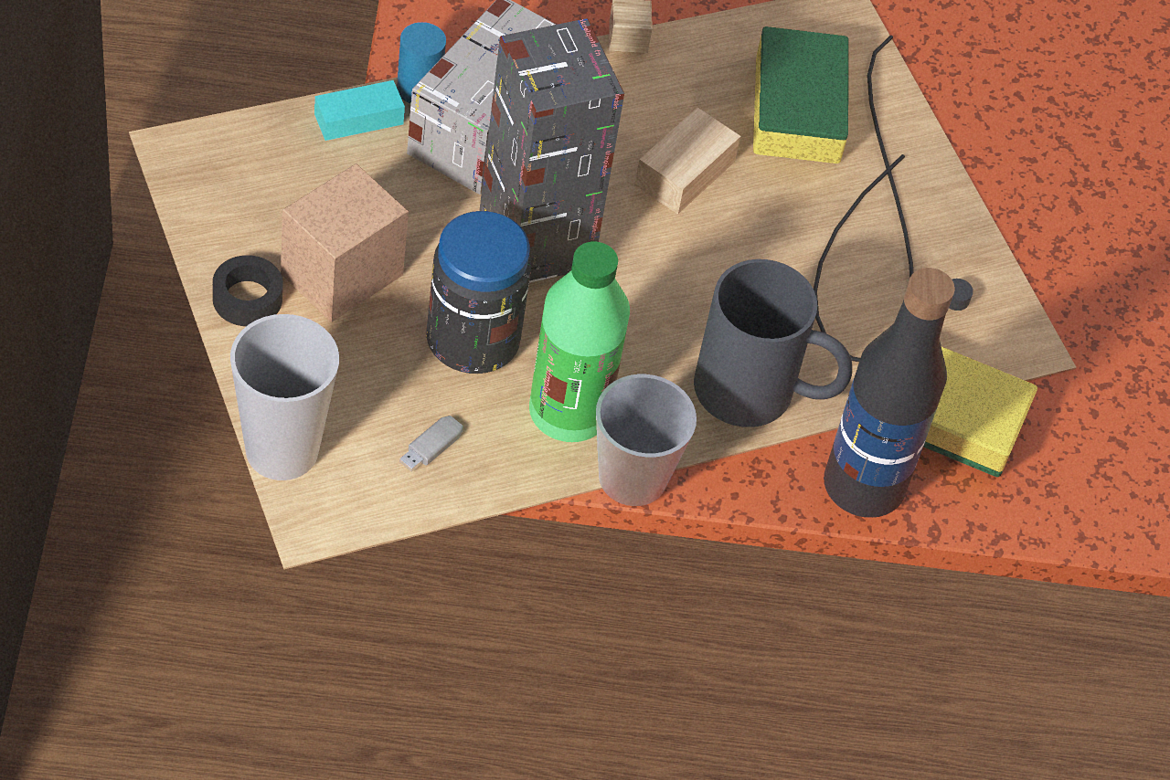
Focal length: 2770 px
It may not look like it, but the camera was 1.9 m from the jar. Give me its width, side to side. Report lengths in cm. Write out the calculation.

Depth = 190.0 cm (from the question)
Endpoints: (430, 287), (527, 297)
Apparent size = √((527 - 430)² + (297 - 287)²) = 98 px
Actual size = depth × apparent size / focal length = 190.0 × 98 / 2770 = 6.7 cm
